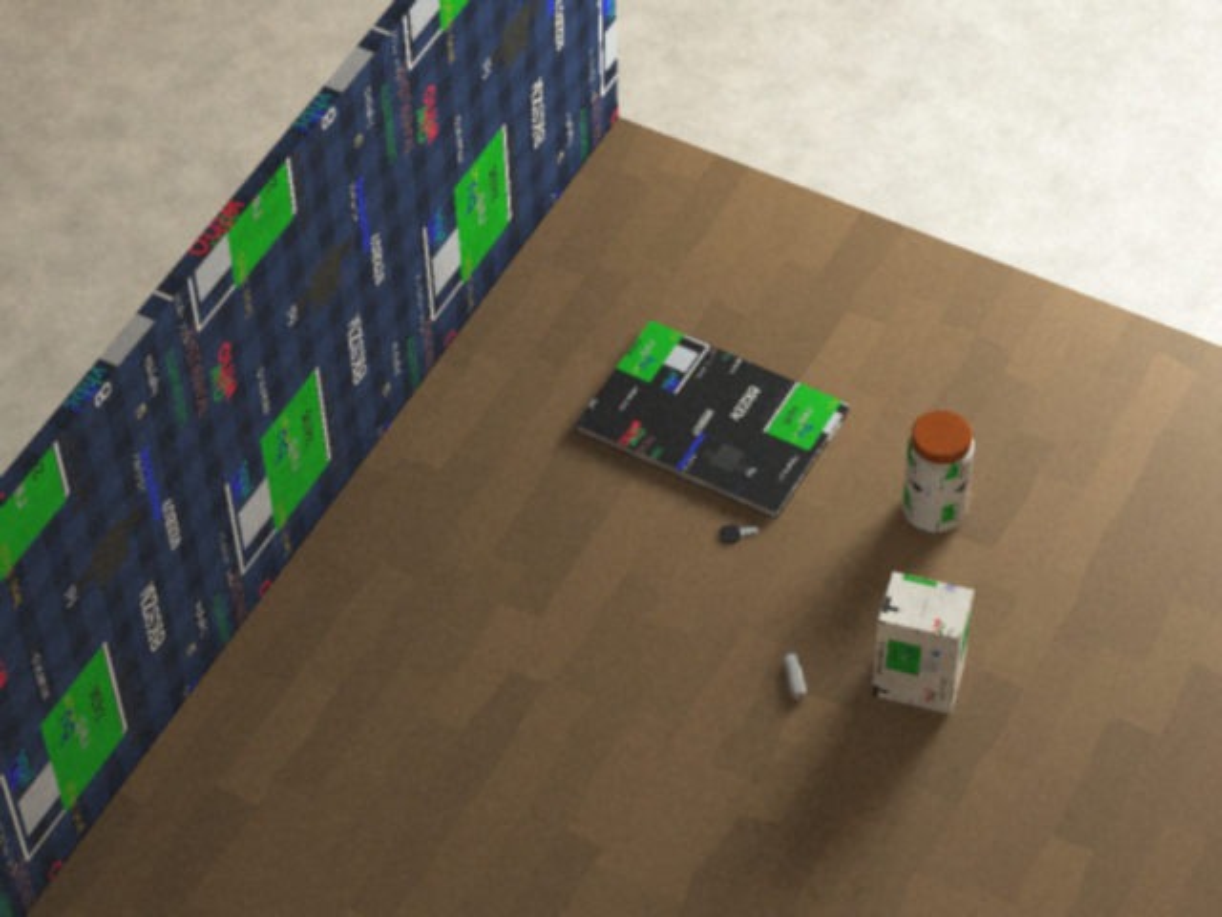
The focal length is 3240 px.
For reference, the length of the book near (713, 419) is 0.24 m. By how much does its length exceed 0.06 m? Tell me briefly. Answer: It works out to 0.18 m.
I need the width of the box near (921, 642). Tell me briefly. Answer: The box near (921, 642) measures 0.09 m across.
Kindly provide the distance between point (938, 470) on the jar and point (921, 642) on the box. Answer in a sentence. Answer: The segment joining point (938, 470) on the jar and point (921, 642) on the box has a length of 0.21 m.
